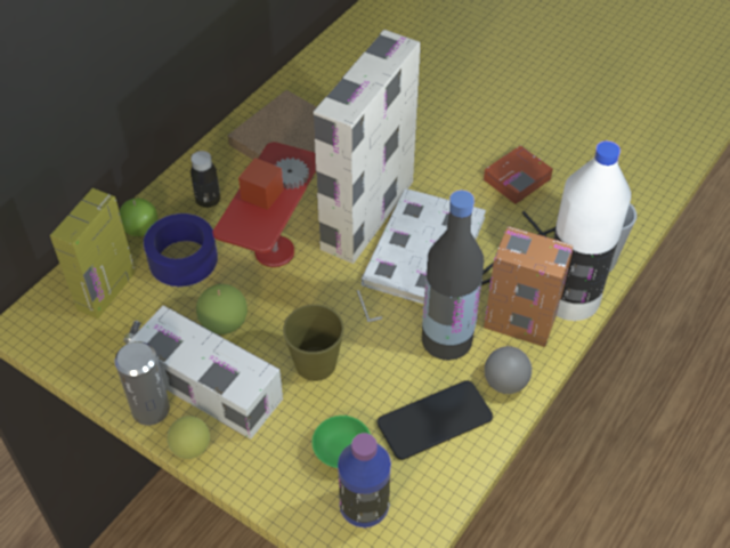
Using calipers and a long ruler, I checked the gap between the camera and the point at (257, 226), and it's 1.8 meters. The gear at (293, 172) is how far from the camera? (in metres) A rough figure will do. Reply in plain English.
The distance from the camera to the gear at (293, 172) is 1.9 meters.
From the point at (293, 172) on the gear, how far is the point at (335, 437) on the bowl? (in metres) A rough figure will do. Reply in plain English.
The 3D distance between the point at (293, 172) on the gear and the point at (335, 437) on the bowl comes to 0.5 meters.
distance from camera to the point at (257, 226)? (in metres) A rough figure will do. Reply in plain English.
The z-distance from the camera to the point at (257, 226) is 1.8 meters.
